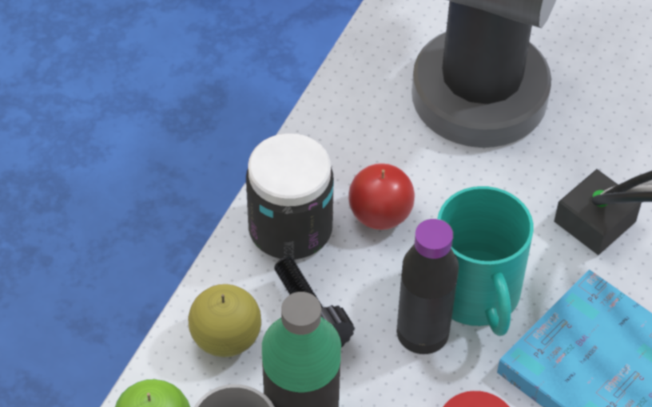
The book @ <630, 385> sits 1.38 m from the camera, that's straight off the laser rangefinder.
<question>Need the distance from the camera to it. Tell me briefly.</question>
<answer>1.38 m from the camera.</answer>
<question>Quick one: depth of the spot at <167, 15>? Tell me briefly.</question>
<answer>Depth: 2.61 m.</answer>
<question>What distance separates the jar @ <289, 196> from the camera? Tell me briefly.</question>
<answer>That's 1.4 m.</answer>
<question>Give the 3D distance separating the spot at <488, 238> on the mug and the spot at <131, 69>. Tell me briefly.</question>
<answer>Straight line: 1.19 m.</answer>
